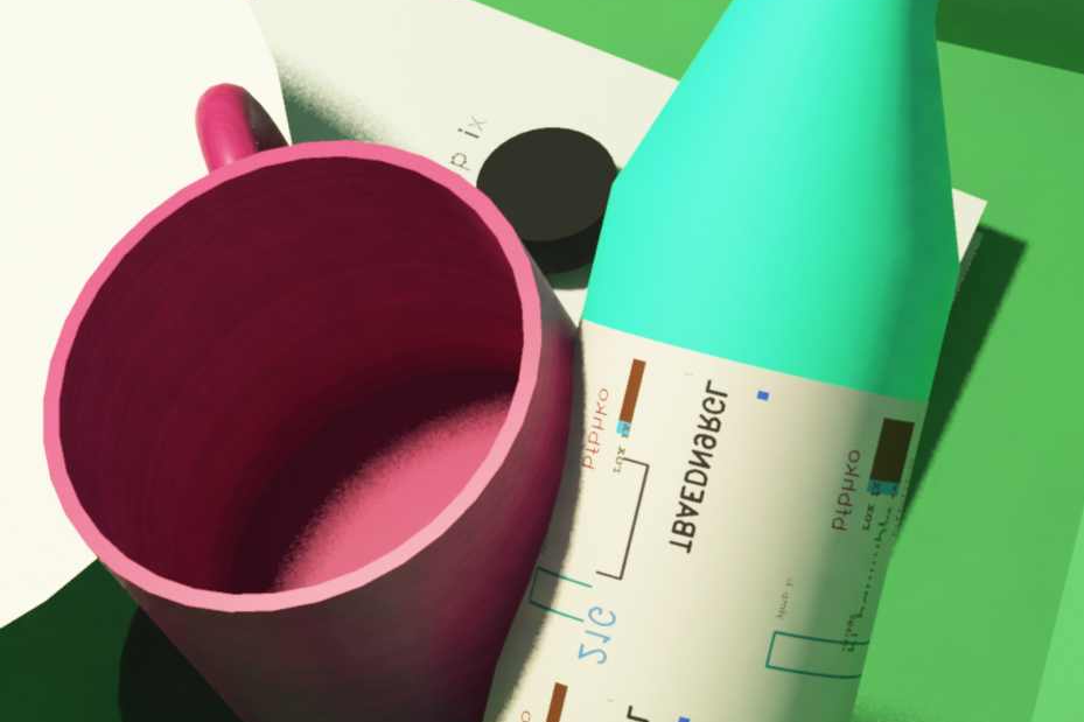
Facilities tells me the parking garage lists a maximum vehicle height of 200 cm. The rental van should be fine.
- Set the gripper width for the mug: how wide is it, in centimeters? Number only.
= 9
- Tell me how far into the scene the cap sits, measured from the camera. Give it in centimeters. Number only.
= 105
